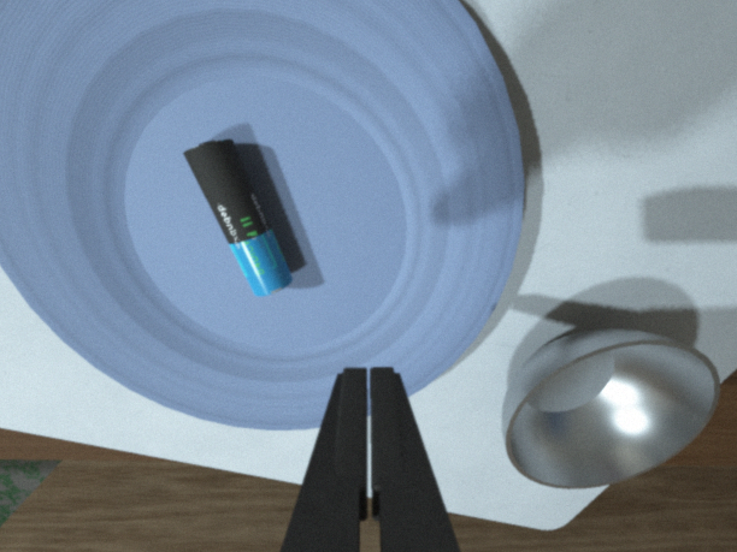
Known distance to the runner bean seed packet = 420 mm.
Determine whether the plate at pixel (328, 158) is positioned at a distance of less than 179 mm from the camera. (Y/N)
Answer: Y
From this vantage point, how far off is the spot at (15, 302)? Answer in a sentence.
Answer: That's 170 mm.
